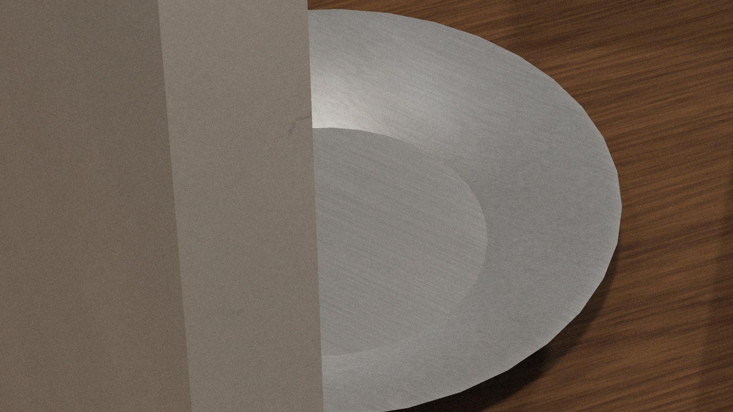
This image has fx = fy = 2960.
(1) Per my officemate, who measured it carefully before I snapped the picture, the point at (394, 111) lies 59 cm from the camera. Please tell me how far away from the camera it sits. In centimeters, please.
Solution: 59
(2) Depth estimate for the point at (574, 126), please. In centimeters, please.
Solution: 57.5
